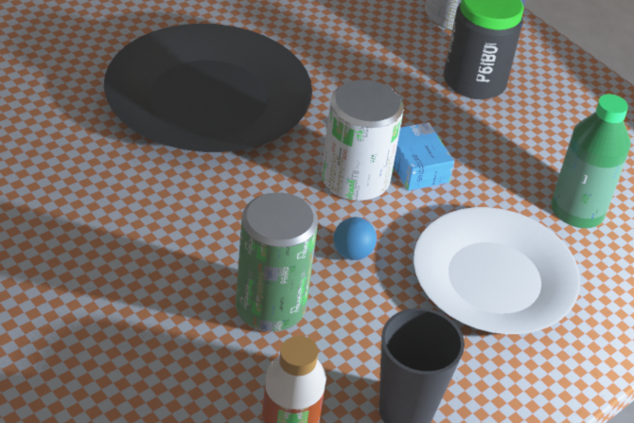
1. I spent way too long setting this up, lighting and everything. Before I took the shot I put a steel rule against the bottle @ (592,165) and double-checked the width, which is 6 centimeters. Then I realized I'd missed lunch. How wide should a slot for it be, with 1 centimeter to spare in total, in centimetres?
That comes to 7 centimeters.
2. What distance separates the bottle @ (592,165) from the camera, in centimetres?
119 centimeters from the camera.
